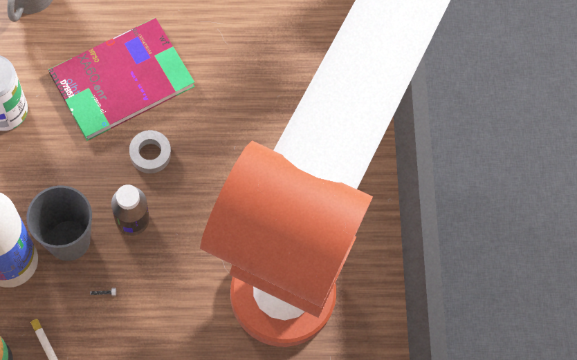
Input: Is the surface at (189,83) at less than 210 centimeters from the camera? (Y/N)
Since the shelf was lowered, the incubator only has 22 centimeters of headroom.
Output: Y
